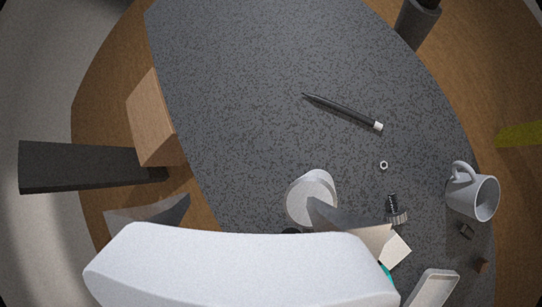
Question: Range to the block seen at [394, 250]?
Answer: The block seen at [394, 250] sits about 216 mm away.

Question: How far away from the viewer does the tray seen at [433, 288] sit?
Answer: Close to 212 mm.

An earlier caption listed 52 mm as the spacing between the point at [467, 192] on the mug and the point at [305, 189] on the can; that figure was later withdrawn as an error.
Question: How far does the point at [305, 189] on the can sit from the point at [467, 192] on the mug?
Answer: About 255 mm apart.

